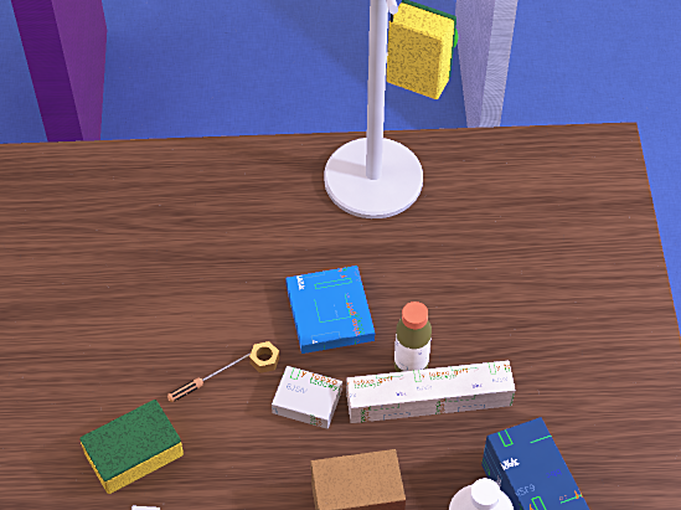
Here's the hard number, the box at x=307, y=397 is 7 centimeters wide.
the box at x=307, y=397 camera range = 168 centimeters.
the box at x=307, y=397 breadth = 7 centimeters.
